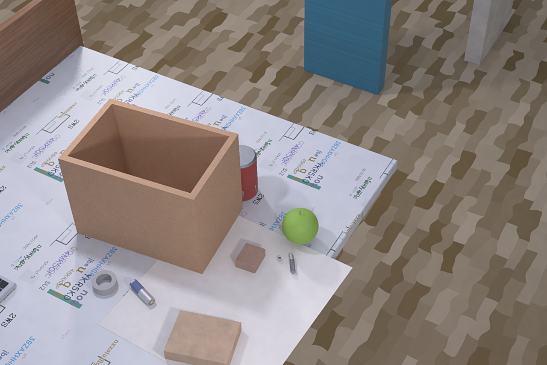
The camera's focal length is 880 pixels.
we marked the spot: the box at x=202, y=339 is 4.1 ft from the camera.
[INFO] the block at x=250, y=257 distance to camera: 4.5 ft
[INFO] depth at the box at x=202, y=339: 4.1 ft
